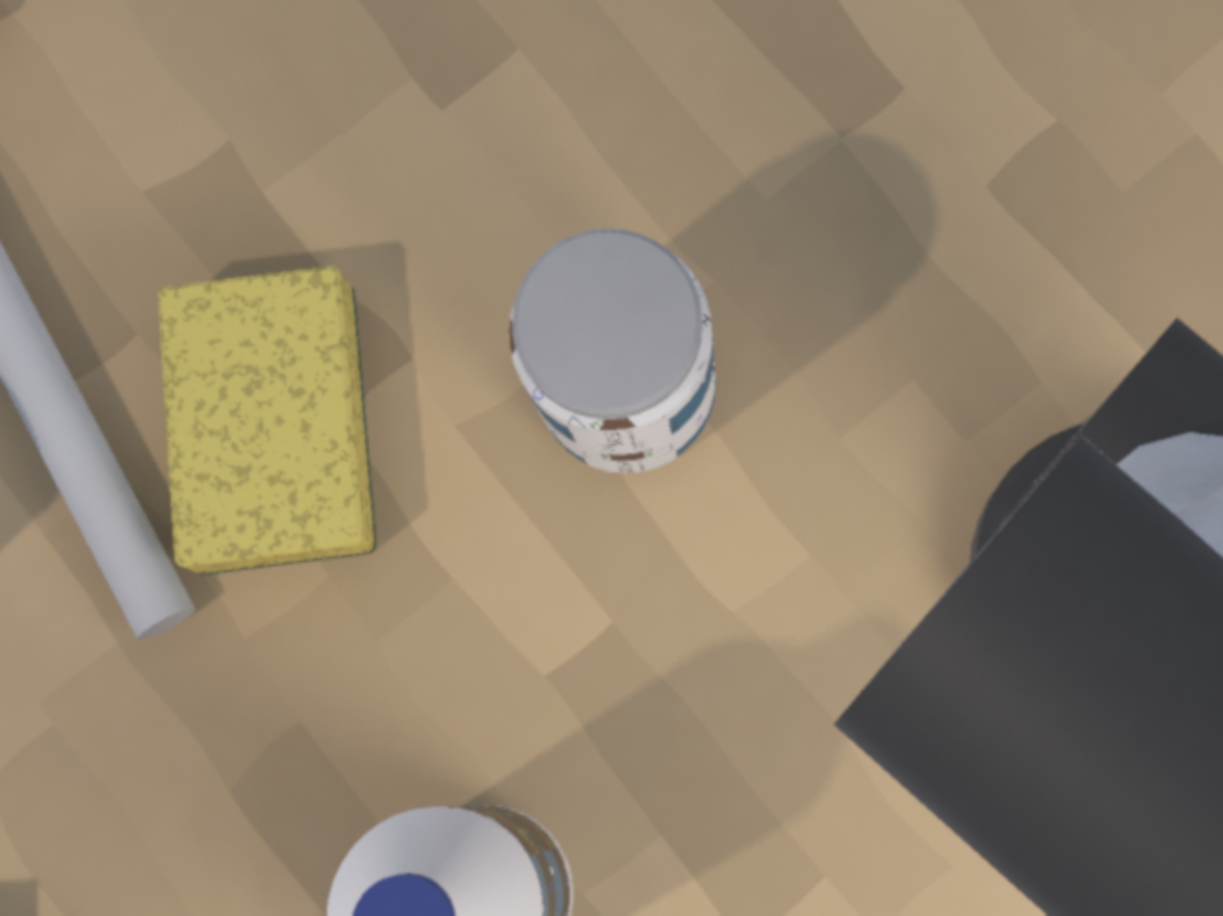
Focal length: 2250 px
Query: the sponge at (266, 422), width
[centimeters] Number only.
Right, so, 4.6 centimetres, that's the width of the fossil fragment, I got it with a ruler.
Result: 7.7
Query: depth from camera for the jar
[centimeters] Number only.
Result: 79.3
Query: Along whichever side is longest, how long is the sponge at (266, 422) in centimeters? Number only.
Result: 11.5
